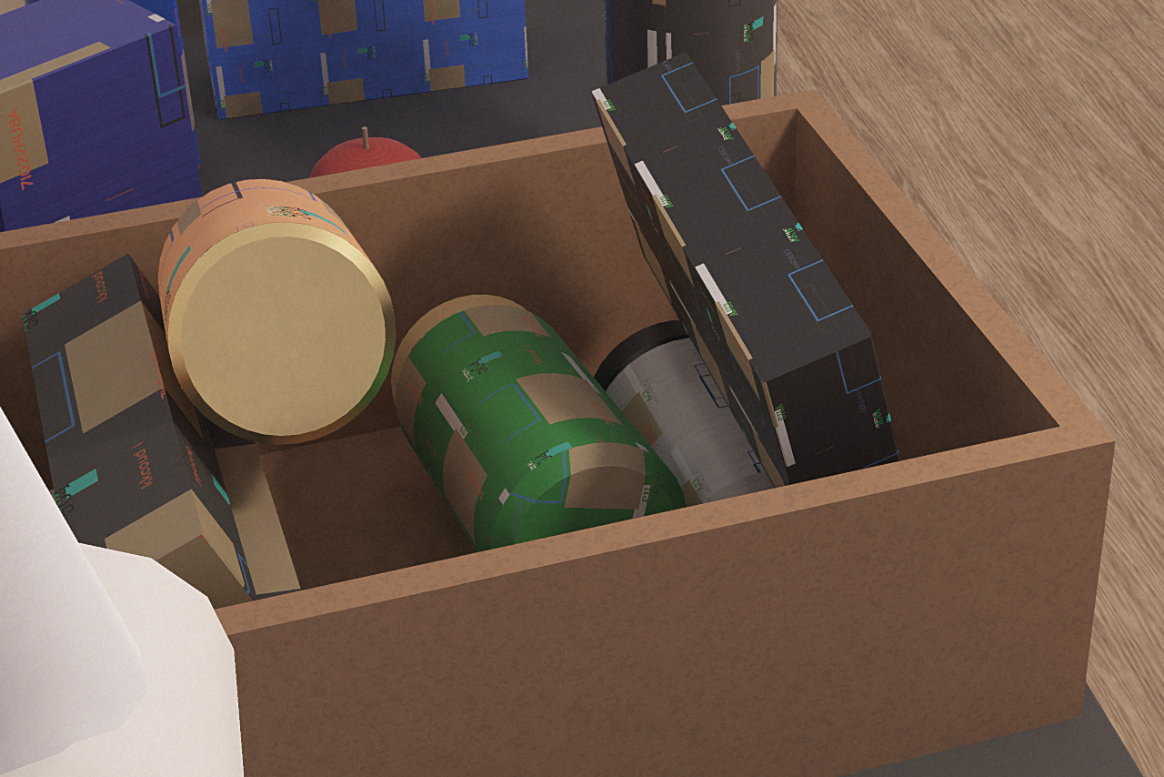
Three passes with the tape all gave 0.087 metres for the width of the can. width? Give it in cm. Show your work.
Real size ≈ 8.7 cm, as given
There's nothing to calculate: the width is 8.7 cm.
